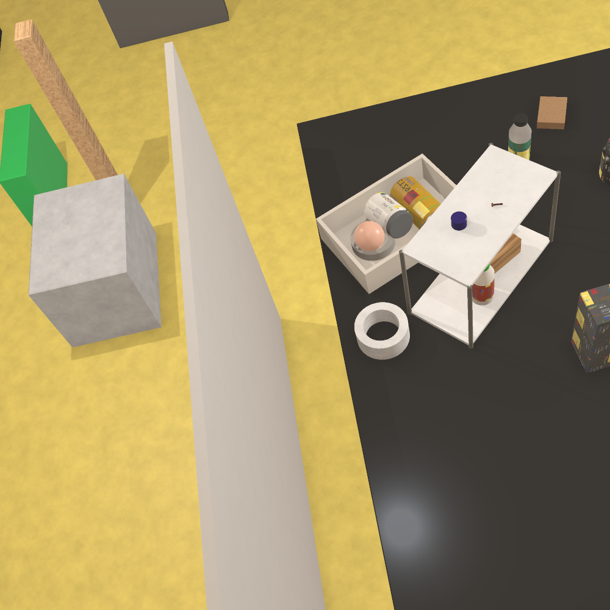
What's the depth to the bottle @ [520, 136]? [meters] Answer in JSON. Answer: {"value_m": 1.85}
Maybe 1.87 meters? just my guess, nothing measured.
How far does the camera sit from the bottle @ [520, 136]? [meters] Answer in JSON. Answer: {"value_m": 1.85}
